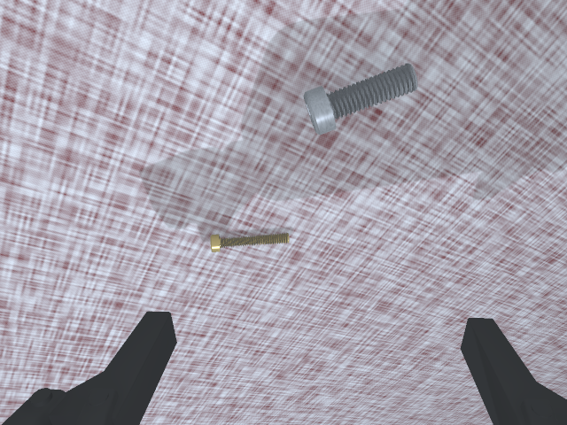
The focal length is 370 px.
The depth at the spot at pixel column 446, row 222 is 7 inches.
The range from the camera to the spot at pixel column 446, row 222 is 7 inches.
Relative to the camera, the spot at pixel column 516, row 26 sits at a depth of 5 inches.
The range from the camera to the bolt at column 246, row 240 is 6 inches.
